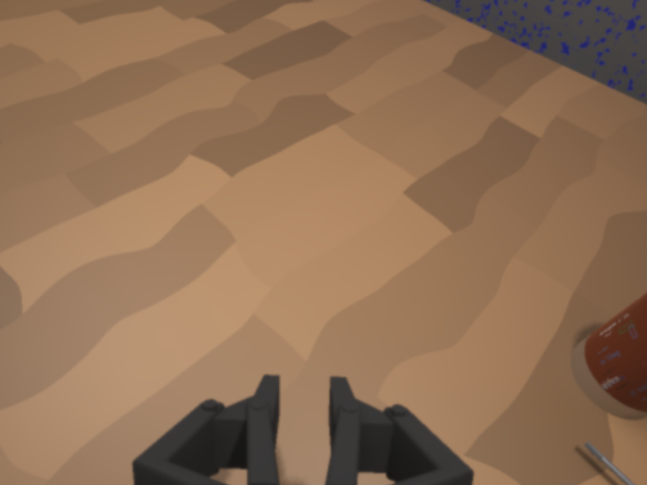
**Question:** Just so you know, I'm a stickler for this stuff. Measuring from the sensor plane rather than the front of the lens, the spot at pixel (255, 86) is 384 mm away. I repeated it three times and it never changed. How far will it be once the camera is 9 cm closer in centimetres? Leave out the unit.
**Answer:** 29.4

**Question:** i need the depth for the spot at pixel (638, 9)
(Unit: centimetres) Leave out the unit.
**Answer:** 46.4

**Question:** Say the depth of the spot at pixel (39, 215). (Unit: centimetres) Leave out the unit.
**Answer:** 26.6

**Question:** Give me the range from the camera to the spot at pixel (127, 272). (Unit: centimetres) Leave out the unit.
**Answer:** 24.9

